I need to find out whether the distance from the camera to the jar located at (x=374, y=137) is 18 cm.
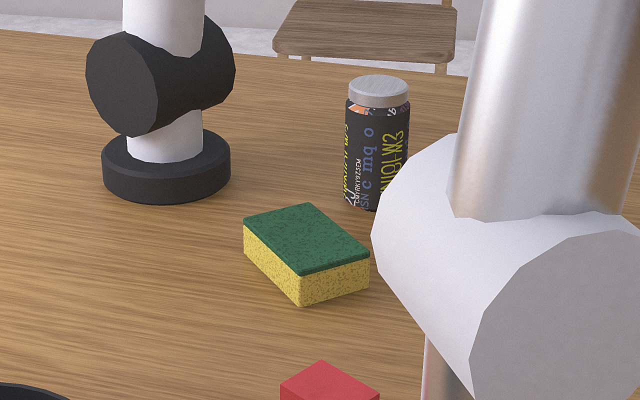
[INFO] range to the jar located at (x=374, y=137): 93 cm
